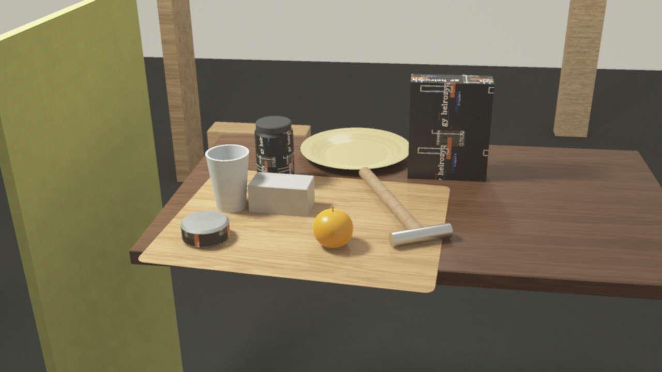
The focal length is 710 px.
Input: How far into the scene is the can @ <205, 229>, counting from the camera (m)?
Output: 1.23 metres
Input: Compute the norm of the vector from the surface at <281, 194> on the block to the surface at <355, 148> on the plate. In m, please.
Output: 0.36 metres
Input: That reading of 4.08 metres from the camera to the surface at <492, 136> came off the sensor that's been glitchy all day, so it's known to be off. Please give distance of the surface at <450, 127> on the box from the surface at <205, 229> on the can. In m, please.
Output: 0.54 metres
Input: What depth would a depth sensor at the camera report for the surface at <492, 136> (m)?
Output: 4.27 metres
